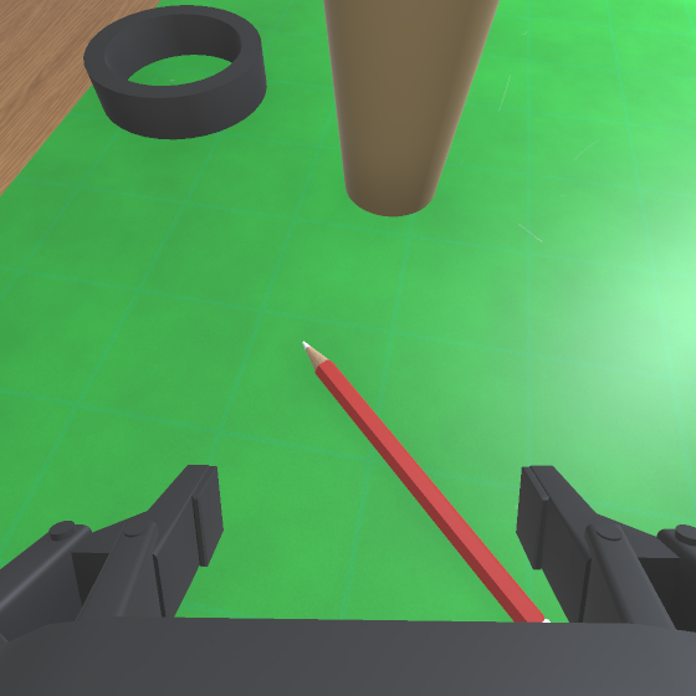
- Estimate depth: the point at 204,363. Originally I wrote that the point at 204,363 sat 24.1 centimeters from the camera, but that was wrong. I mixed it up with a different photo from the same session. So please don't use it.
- 19.9 centimeters.
